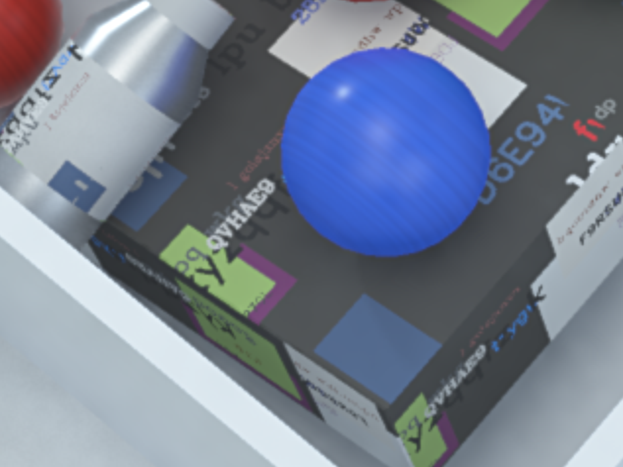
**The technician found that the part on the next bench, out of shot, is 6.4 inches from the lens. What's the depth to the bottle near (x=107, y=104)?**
41 inches.

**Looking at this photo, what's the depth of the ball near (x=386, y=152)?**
Roughly 39.2 inches.

